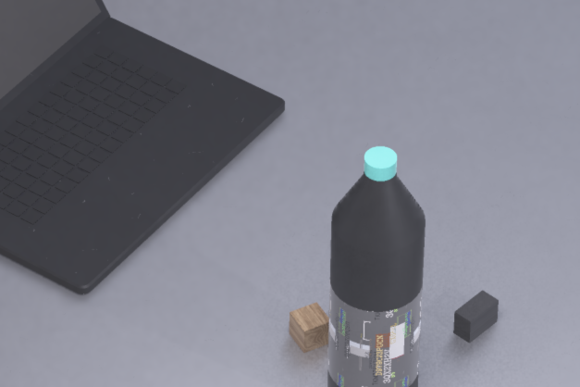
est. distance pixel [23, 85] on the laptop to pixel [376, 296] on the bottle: 2 feet.
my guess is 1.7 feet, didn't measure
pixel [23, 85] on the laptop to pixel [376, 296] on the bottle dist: 2 feet.
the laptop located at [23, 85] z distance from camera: 14.3 feet.
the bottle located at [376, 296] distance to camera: 12.8 feet.
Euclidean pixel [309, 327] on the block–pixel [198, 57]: 1.5 feet.
